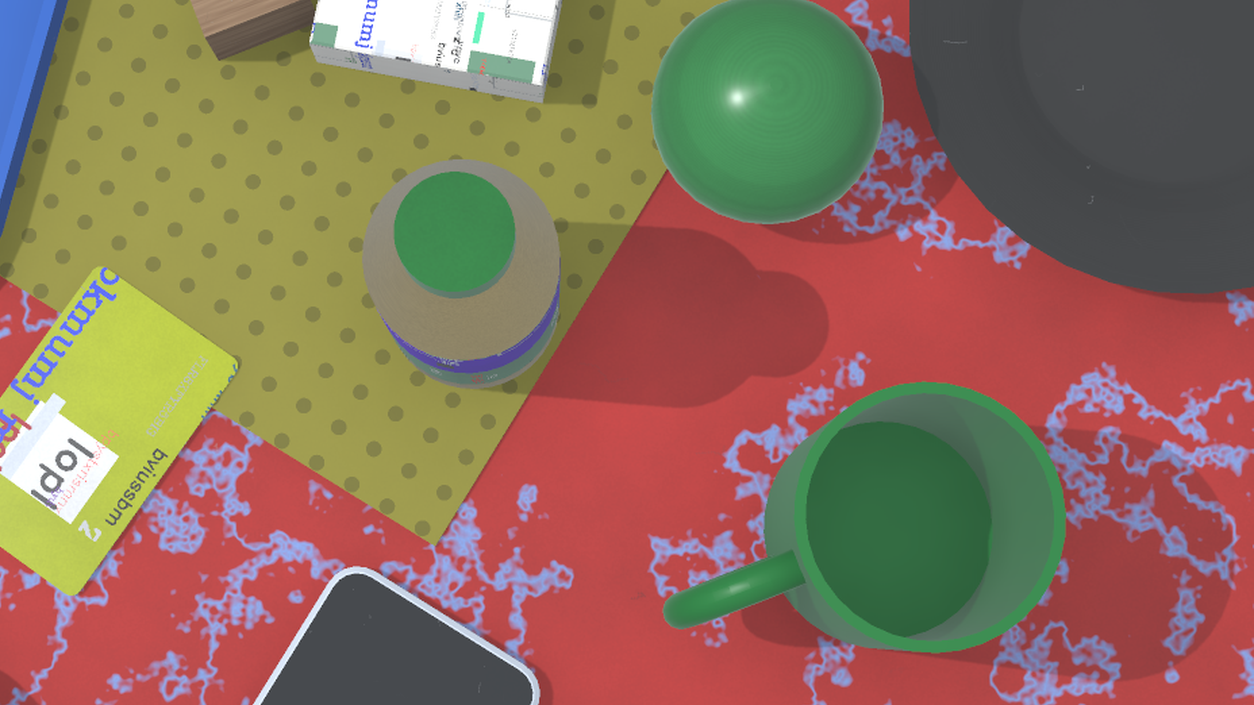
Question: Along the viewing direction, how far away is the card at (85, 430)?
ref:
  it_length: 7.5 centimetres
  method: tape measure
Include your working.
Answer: Real size ≈ 7.5 cm, as given
Endpoints: (1, 548), (169, 313)
Apparent size = √((169 - 1)² + (548 - 313)²) = 289 px
Focal length ≈ 2540 px
Distance from the camera = focal length · real size / apparent size = 2540 · 7.5 / 289 = 65.9 cm
